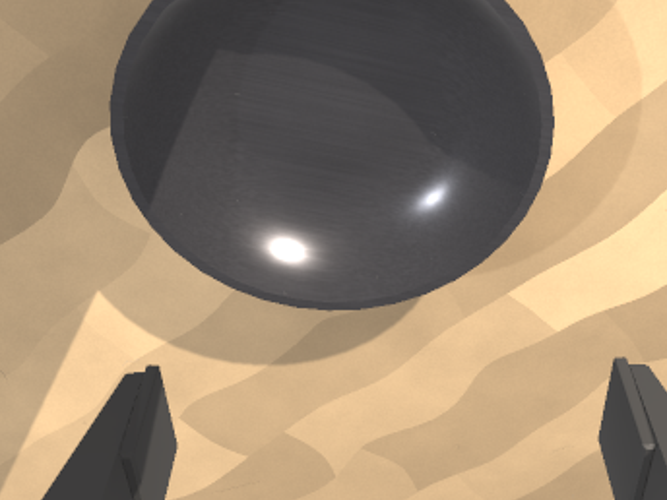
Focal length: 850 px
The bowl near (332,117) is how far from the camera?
It's about 223 mm away.
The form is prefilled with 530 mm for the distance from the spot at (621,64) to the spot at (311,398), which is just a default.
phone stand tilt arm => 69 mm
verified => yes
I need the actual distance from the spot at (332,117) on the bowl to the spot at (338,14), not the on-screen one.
They're about 28 mm apart.
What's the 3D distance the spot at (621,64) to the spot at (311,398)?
Close to 151 mm.
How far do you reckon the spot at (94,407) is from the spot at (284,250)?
They're about 107 mm apart.
